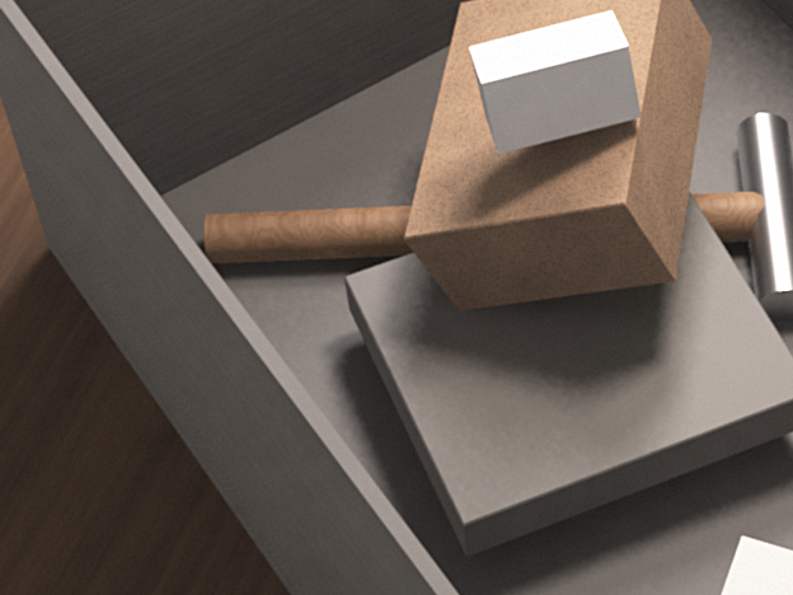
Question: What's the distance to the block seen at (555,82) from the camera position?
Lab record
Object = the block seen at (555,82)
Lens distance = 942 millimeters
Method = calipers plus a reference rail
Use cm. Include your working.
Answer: Distance from the camera ≈ 94.2 cm, as given
Answer: 94.2 cm
